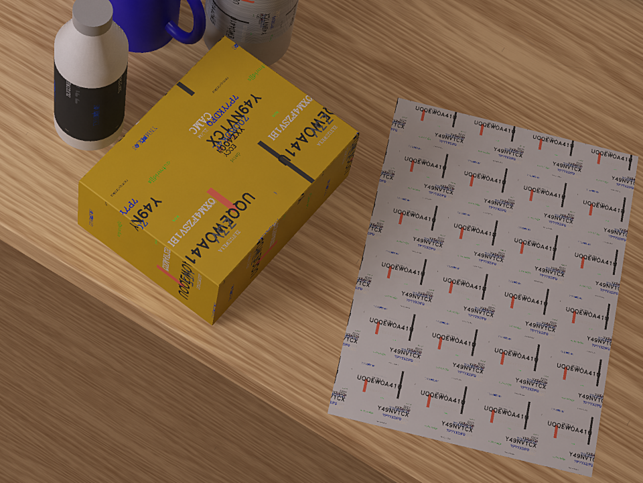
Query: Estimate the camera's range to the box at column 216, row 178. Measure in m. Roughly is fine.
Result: 1.5
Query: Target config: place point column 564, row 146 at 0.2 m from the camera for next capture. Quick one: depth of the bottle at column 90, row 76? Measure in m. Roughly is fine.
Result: 1.5
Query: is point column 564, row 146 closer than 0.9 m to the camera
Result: no
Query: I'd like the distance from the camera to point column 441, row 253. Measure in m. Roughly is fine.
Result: 1.6
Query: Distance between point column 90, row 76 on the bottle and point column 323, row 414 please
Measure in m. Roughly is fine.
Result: 0.3
